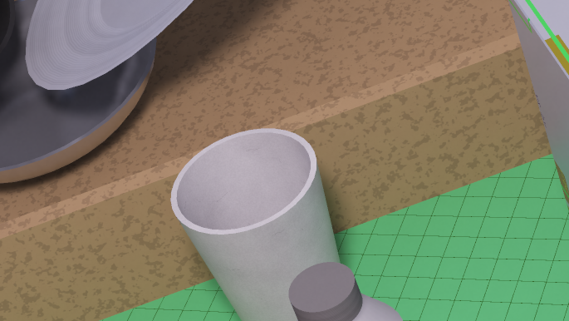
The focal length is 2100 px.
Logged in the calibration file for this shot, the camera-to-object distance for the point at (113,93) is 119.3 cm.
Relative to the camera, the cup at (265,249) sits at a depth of 94.1 cm.
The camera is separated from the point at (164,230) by 103.7 cm.
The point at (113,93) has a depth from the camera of 119.3 cm.
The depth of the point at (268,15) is 121.2 cm.
